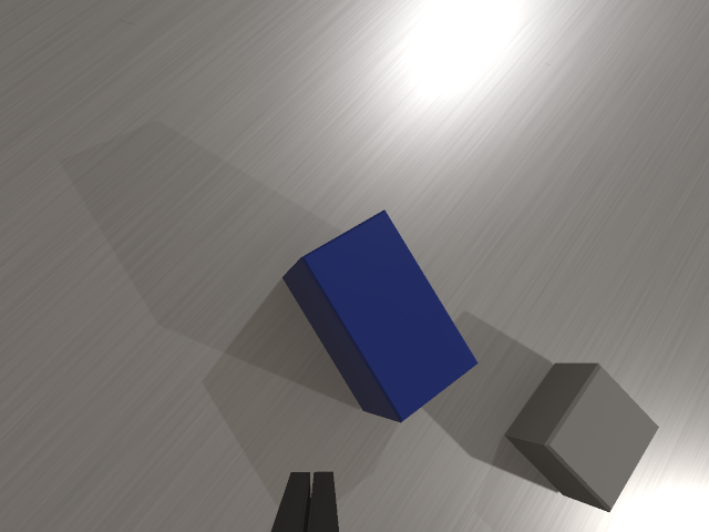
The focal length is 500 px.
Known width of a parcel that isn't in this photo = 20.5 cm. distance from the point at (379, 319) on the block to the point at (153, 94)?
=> 14.2 cm
